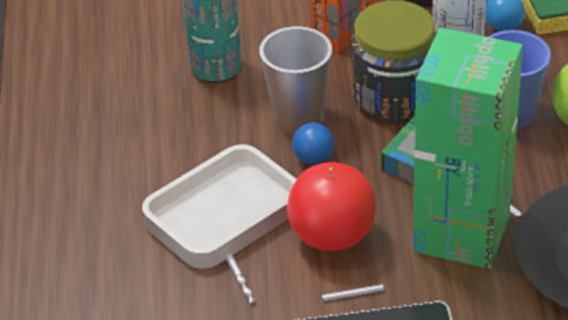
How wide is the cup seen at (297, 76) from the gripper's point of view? 6cm
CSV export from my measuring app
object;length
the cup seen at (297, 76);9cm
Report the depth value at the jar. 152cm
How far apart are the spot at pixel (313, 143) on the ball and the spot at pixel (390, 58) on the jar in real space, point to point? 11cm
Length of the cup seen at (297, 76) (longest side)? 9cm
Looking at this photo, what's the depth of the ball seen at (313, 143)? 151cm
